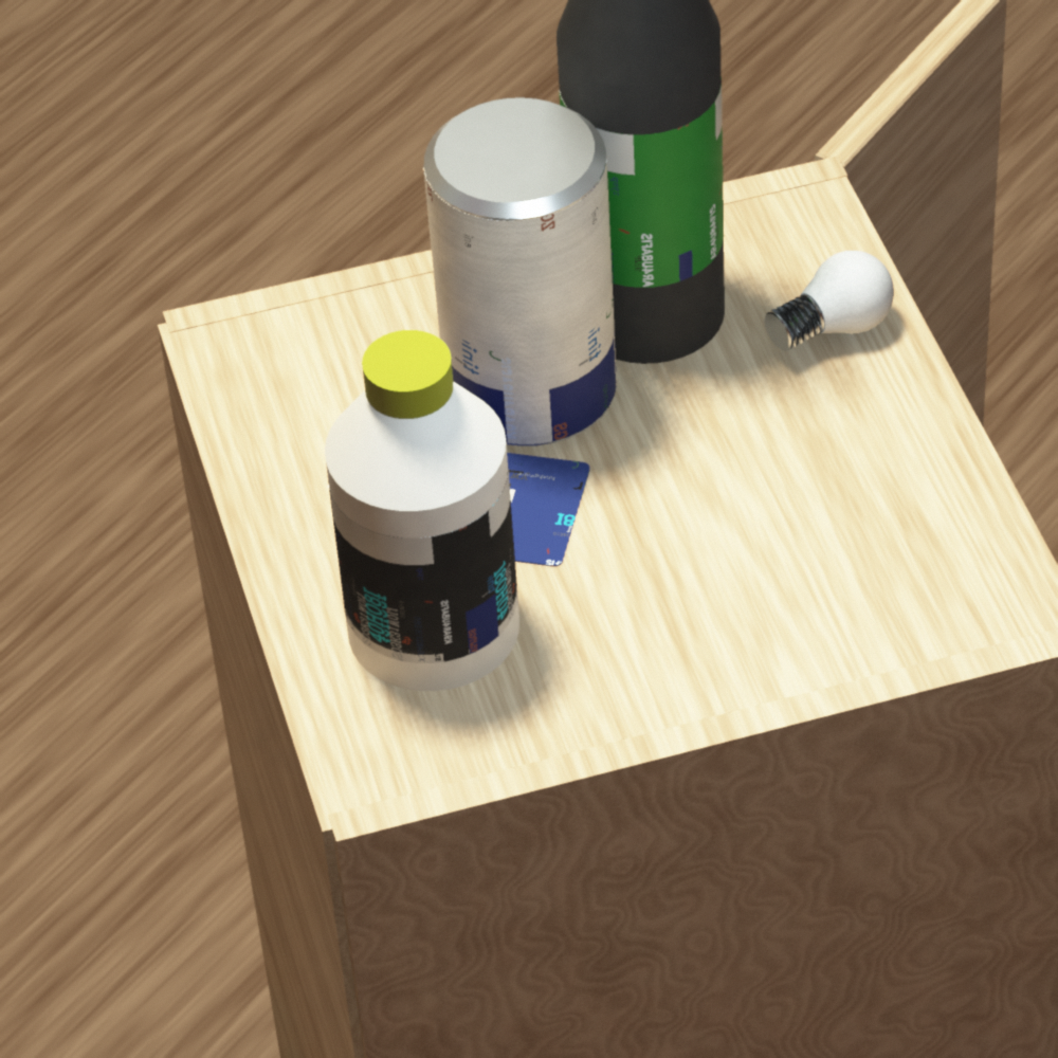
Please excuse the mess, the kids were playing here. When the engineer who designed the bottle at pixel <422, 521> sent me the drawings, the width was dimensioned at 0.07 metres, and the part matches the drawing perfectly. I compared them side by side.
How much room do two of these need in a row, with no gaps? It works out to 0.14 metres.
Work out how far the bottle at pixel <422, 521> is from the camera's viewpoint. It's 1.42 metres away.
